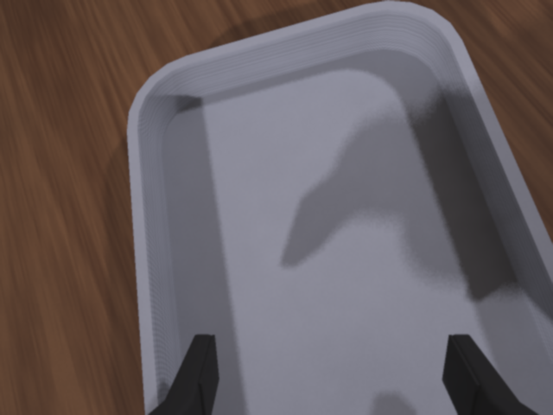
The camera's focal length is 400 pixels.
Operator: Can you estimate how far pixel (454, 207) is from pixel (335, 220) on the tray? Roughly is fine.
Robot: 4 cm.
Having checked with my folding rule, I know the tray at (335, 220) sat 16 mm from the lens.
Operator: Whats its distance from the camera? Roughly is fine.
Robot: About 16 cm, going by the photo. Is 16 mm a typo?
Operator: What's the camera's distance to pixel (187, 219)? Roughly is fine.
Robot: 17 cm.
